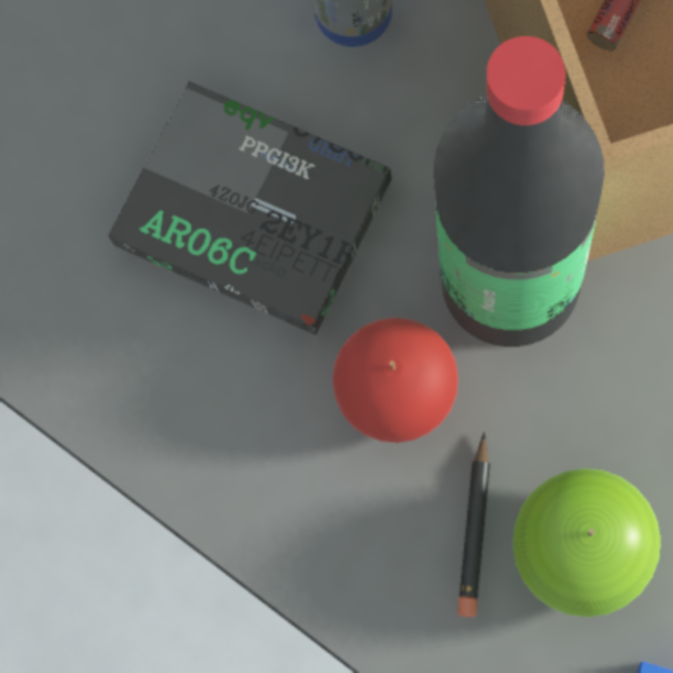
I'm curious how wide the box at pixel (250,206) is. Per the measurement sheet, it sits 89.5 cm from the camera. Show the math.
Distance = 89.5 cm (your figure)
Edges: (148, 160), (356, 253)
Span in the image = sqrt((356 - 148)^2 + (253 - 160)^2) = 228 px
Focal length ≈ 1820 px
Physical span = distance * span in the image / focal length = 89.5 * 228 / 1820 = 11.2 cm
